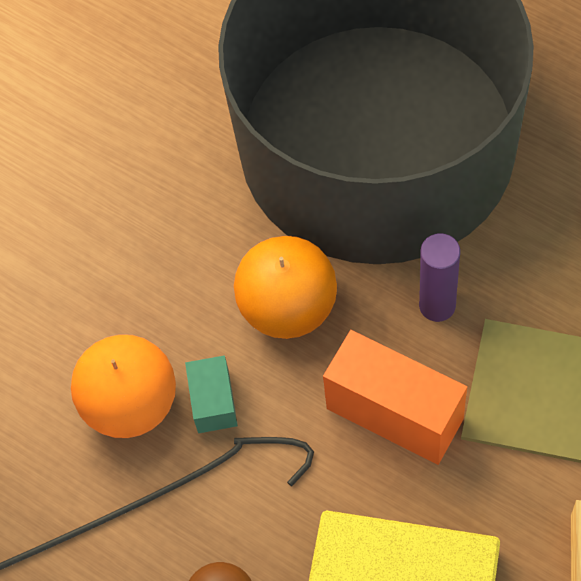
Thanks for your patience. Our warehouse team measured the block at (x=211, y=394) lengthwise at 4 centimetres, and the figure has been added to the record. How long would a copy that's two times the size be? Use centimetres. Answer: 8 centimetres
